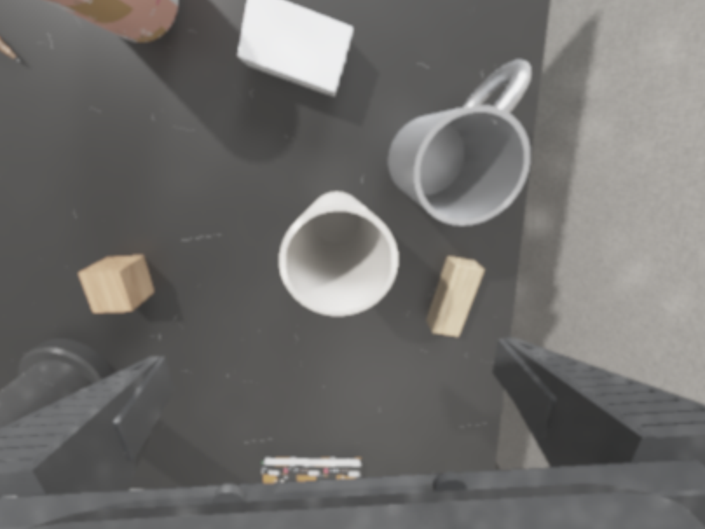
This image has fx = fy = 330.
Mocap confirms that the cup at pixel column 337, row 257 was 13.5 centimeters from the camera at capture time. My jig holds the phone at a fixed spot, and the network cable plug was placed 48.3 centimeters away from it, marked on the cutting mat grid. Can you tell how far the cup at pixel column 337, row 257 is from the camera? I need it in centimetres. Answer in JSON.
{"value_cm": 13.5}

